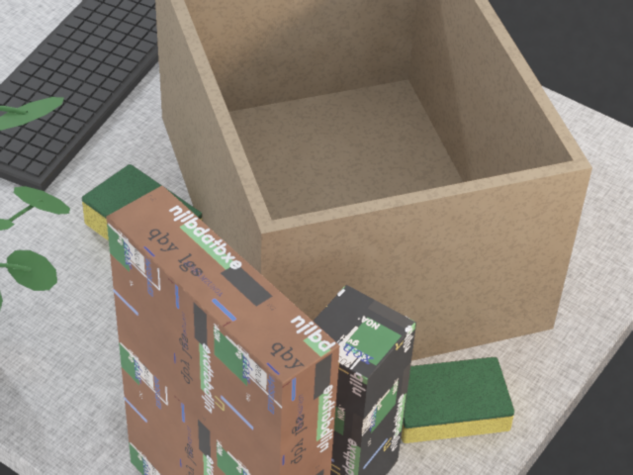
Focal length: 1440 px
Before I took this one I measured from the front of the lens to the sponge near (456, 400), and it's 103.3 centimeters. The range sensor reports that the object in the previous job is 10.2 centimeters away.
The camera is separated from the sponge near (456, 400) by 103.3 centimeters.
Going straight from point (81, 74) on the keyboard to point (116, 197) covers 17.6 centimeters.
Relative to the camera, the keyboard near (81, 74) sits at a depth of 127.7 centimeters.
